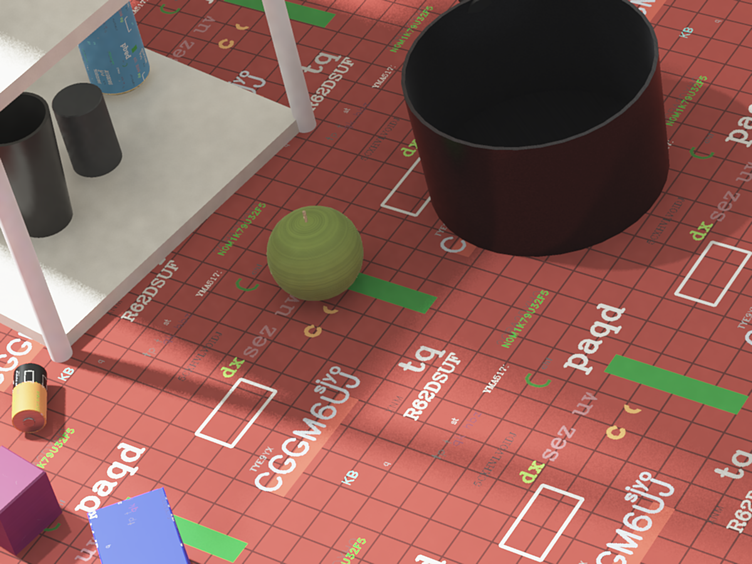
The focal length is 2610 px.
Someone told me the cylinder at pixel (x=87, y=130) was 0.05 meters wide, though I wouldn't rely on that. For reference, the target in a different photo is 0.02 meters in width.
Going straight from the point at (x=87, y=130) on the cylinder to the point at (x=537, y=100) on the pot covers 0.37 meters.
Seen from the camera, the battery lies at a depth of 1.97 meters.
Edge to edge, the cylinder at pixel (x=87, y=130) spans 0.04 meters.
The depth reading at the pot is 2.15 meters.
